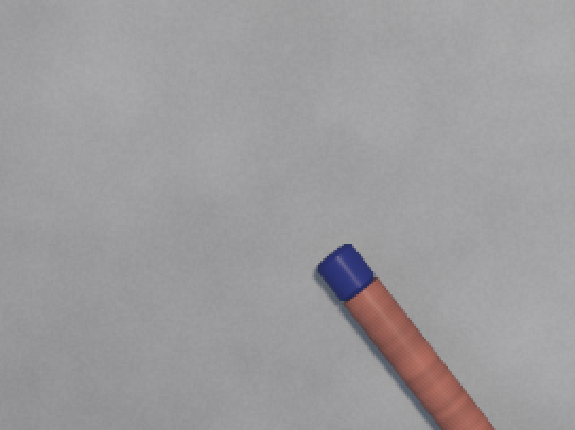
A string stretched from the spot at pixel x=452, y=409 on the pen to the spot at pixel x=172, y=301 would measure 66 mm.
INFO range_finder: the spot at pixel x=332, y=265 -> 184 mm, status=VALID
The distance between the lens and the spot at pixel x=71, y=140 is 200 mm.
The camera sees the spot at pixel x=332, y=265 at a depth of 184 mm.
